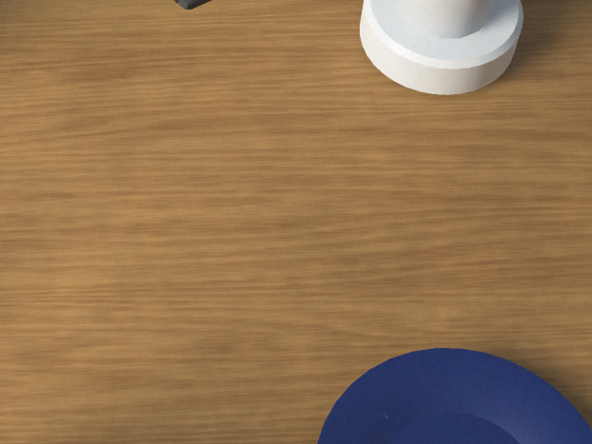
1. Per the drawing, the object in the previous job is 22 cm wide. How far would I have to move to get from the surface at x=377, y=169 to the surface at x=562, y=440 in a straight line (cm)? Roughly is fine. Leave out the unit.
21
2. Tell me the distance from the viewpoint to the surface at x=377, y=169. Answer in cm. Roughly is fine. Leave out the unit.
82
